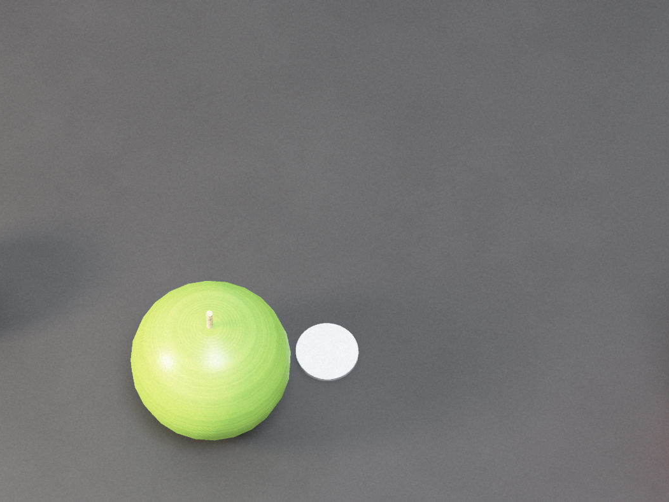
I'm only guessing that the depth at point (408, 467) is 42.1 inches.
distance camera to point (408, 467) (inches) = 38.8
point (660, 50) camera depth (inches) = 42.8
